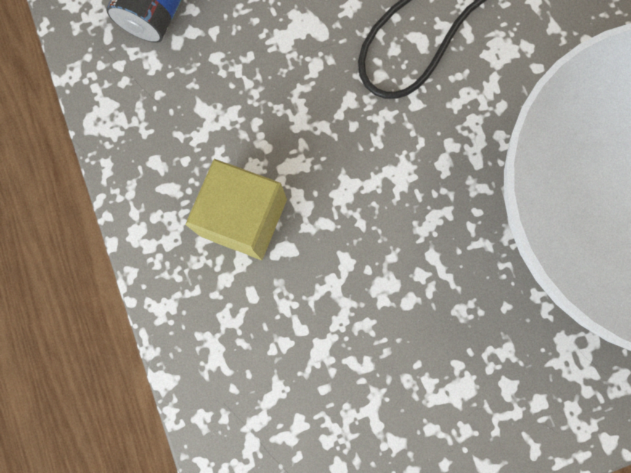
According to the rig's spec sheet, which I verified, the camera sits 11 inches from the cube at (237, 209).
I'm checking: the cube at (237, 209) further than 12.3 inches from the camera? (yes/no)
No
